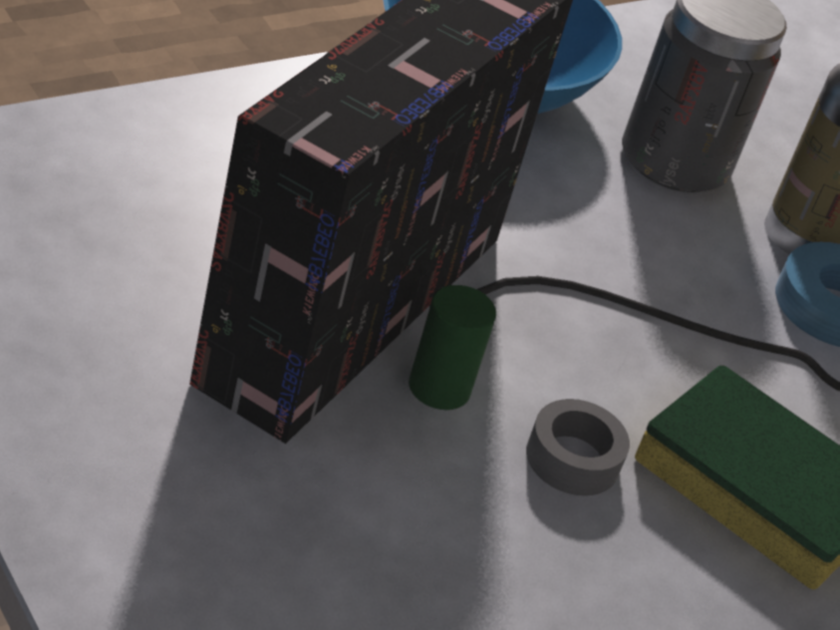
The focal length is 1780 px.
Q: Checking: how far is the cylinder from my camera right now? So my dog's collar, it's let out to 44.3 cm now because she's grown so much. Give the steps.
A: Physical span ≈ 6.5 cm
Opposite edges: (432, 407), (470, 287)
Span in pixels = √((470 − 432)² + (407 − 287)²) = 126 px
Depth = focal length × physical span / span in pixels = 1780 × 6.5 / 126 = 91.8 cm
